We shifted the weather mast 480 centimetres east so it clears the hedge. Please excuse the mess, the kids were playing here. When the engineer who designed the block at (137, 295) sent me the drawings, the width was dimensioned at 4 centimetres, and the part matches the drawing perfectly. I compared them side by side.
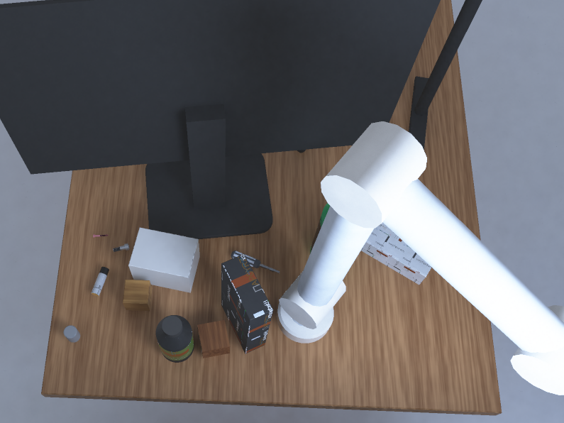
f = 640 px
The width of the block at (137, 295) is 4 centimetres.
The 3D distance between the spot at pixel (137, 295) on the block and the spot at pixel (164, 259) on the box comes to 7 centimetres.
